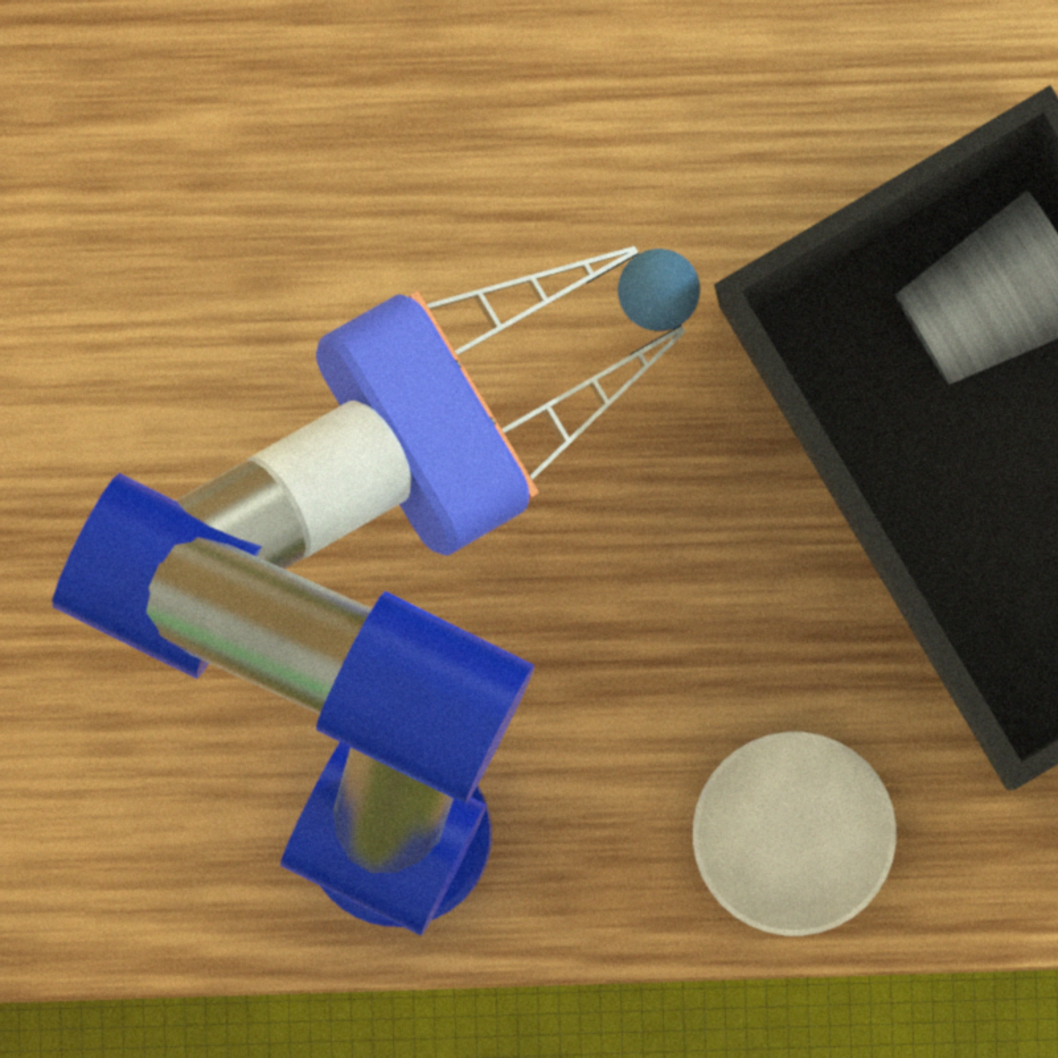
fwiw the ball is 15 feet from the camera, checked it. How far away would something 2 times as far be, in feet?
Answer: 30 feet.
